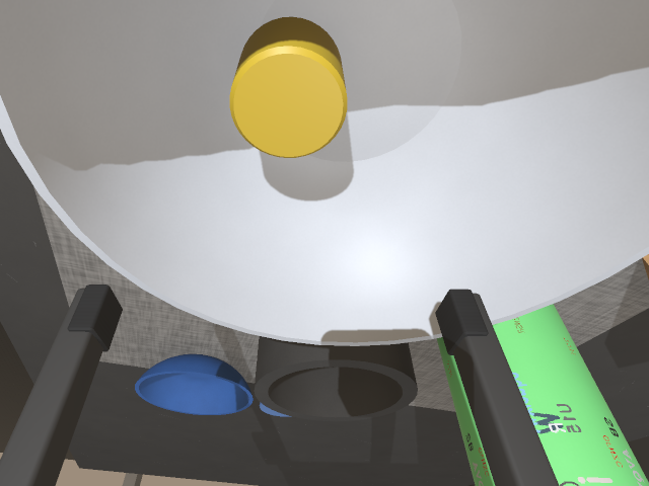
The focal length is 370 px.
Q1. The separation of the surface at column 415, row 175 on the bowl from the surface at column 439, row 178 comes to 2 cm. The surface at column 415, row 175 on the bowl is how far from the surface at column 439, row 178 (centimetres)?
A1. 2 cm

